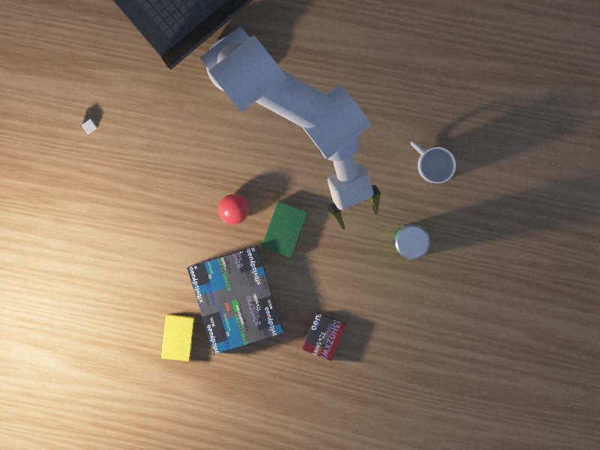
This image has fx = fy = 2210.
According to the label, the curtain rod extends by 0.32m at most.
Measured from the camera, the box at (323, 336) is 4.78m away.
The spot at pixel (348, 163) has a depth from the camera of 4.32m.
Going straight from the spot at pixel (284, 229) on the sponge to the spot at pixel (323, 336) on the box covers 0.25m.
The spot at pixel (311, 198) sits 4.81m from the camera.
